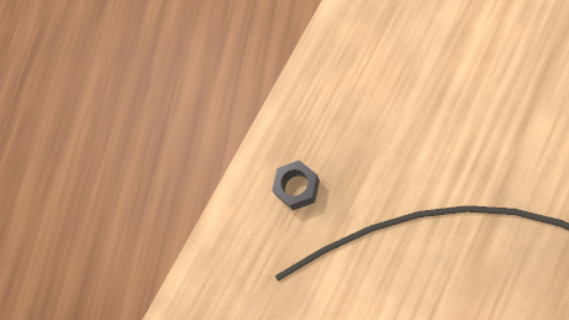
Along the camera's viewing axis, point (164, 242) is 9.9 inches out.
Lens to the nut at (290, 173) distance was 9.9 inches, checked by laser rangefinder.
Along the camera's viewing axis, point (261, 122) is 10.7 inches out.
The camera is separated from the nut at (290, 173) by 9.9 inches.
